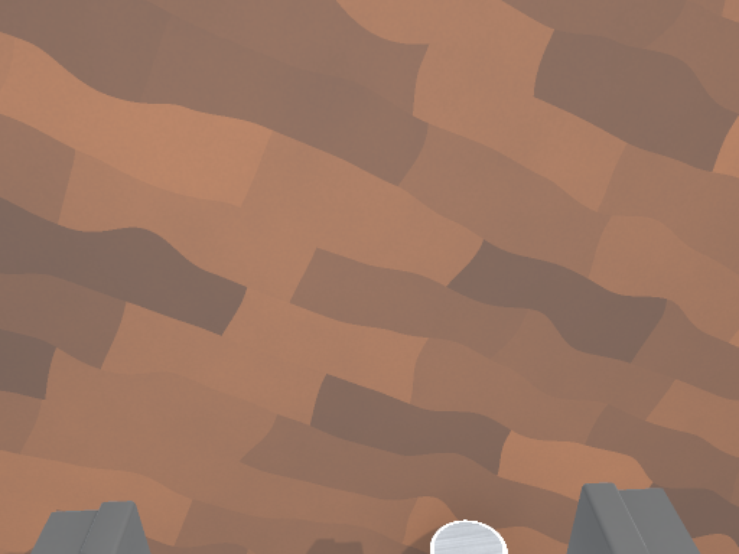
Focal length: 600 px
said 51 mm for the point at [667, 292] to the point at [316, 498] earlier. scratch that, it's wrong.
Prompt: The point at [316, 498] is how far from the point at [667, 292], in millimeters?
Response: The distance from the point at [667, 292] to the point at [316, 498] is 109 mm.

